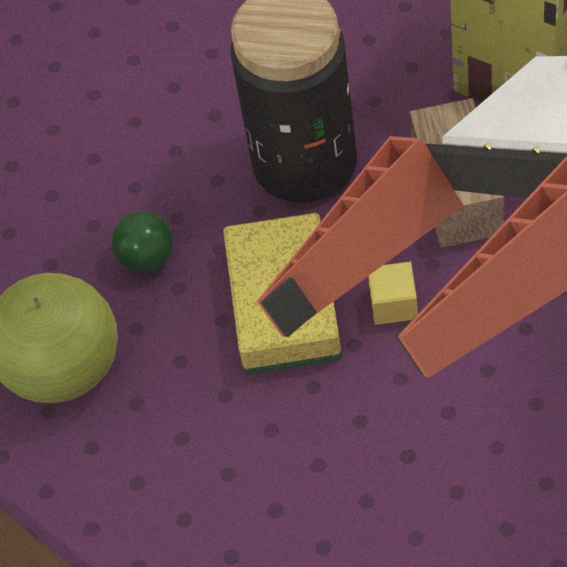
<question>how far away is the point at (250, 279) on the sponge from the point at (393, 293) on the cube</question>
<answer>Around 3.3 in.</answer>
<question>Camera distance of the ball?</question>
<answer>About 43.4 in from the camera.</answer>
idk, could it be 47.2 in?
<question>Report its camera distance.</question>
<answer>43.4 in or so.</answer>
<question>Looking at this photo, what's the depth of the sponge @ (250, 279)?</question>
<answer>About 43.1 in.</answer>
